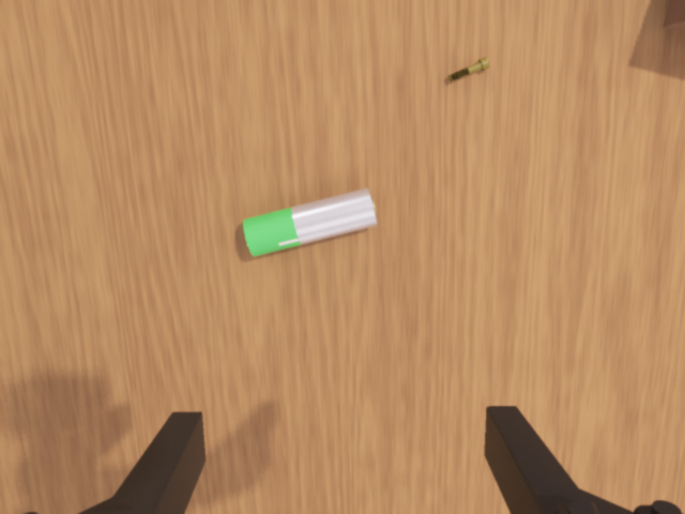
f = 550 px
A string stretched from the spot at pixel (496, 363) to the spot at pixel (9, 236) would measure 293mm.
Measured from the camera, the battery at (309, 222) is 291mm away.
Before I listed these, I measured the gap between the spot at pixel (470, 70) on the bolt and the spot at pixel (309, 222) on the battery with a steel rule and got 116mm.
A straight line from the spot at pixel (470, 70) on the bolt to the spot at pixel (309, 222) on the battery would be 116mm long.
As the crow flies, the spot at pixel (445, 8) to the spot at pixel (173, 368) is 255mm.
